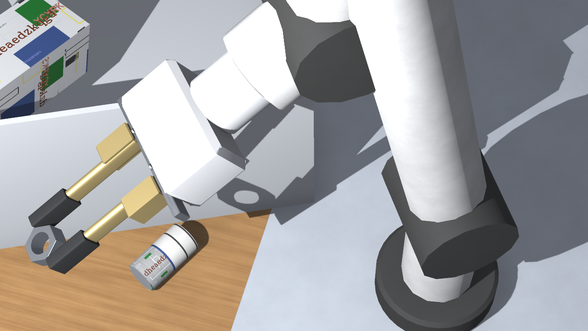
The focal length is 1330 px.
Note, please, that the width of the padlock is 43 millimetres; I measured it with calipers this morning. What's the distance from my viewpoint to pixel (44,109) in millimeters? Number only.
1382
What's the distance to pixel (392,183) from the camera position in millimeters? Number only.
1134
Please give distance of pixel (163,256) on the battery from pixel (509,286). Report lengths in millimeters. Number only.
331
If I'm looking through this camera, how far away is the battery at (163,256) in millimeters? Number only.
1263
